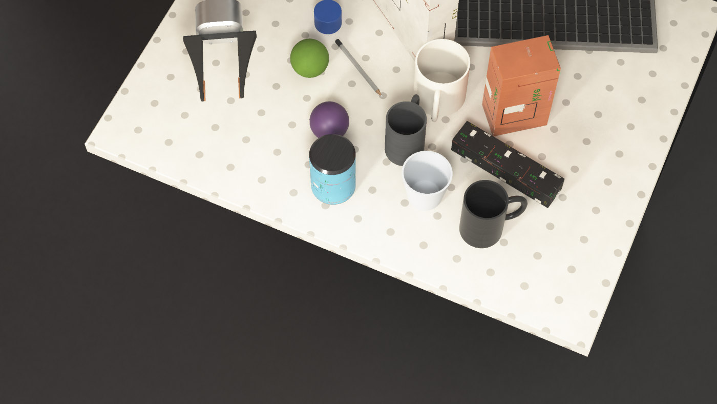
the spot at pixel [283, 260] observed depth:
10.5 feet
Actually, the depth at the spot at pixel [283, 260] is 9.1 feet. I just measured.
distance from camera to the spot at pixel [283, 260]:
9.1 feet
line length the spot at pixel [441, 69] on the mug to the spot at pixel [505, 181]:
0.7 feet
